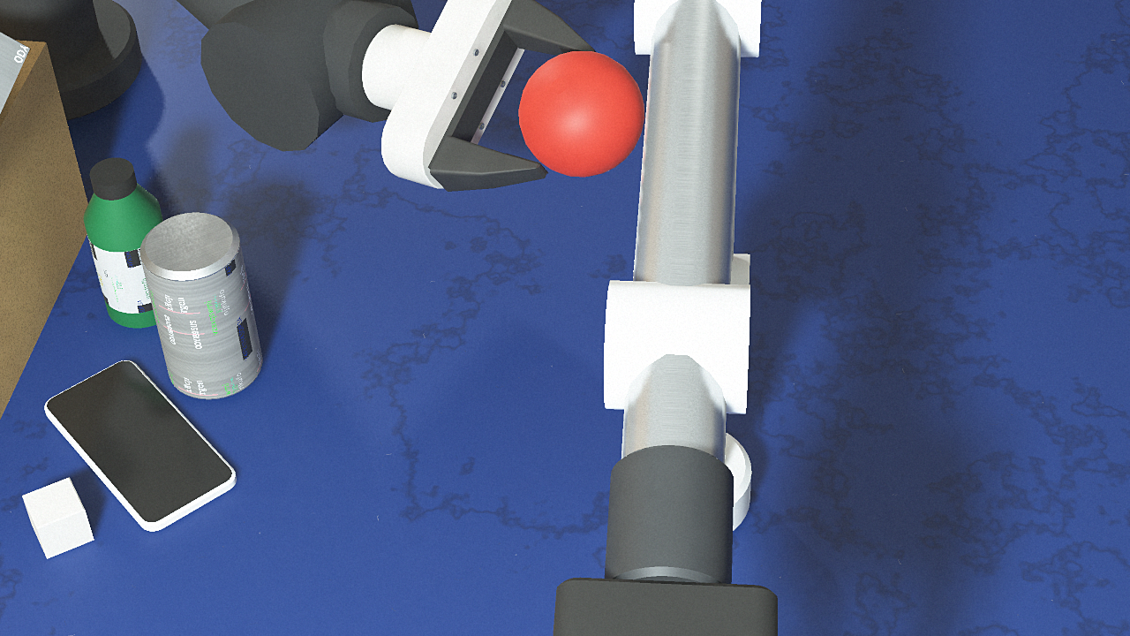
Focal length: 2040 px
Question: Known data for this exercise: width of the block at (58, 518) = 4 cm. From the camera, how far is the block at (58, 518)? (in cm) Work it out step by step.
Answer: Physical size: about 4.0 cm, as given
Edges: (33, 527), (83, 507)
Apparent size = sqrt((83 - 33)^2 + (527 - 507)^2) = 54 px
Depth = focal length * physical size / apparent size = 2040 * 4.0 / 54 = 151.1 cm
